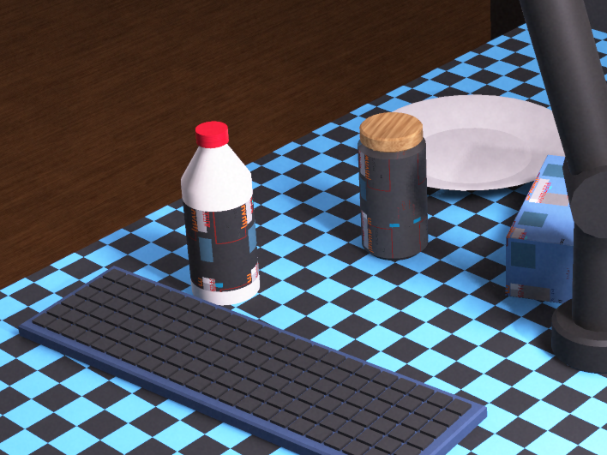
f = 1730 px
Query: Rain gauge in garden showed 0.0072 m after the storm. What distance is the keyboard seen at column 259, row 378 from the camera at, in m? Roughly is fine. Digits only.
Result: 1.5
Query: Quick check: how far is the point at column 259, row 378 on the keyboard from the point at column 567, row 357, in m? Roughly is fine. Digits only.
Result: 0.3
